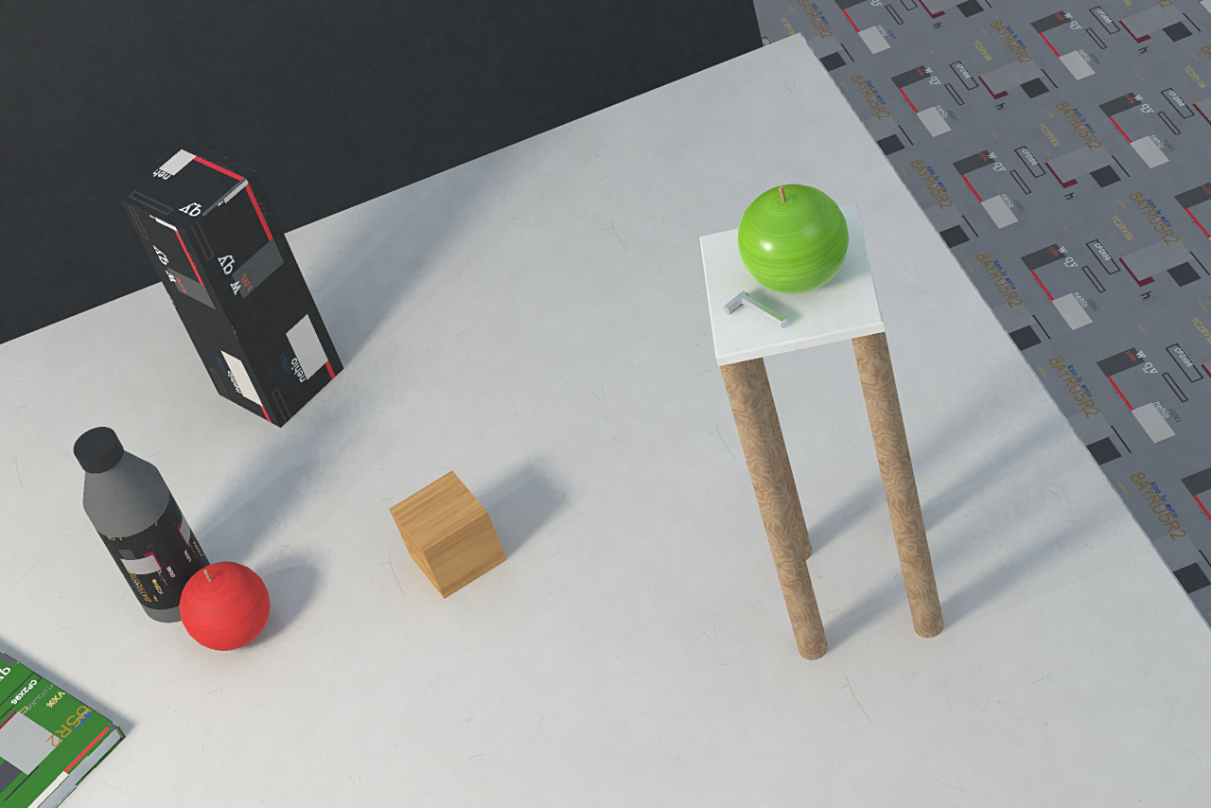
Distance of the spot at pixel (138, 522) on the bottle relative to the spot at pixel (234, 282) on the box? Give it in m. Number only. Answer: 0.2
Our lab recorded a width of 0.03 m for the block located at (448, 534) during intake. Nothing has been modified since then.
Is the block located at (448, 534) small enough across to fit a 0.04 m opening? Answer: yep
